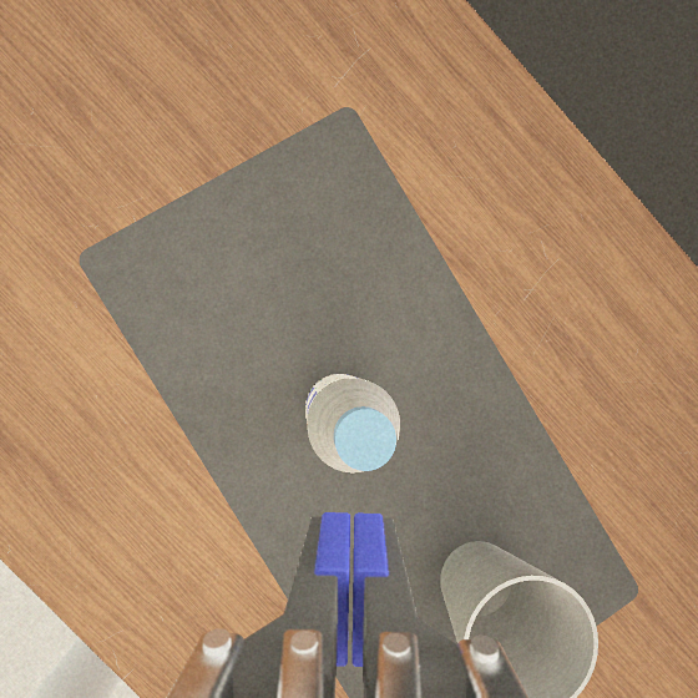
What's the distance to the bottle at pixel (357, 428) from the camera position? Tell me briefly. Along the camera's viewing axis, the bottle at pixel (357, 428) is 23.2 cm out.
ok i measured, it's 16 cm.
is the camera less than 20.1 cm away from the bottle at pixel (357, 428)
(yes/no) Yes.
